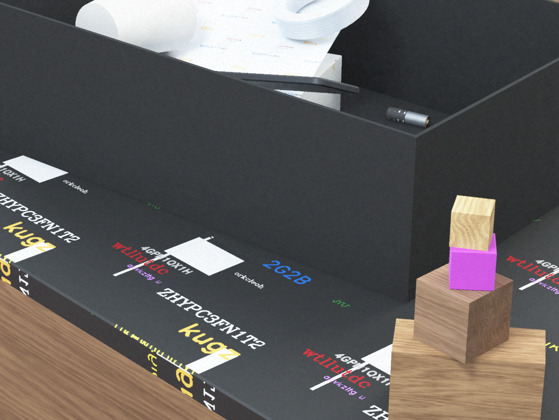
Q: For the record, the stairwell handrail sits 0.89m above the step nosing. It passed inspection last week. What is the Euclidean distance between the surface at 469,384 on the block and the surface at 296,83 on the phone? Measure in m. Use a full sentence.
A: The Euclidean distance from the surface at 469,384 on the block to the surface at 296,83 on the phone measures 0.4m.
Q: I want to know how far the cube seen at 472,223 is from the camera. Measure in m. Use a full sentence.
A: The range from the camera to the cube seen at 472,223 is 1.5m.
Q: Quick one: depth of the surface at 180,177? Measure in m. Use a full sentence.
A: The depth of the surface at 180,177 is 1.9m.
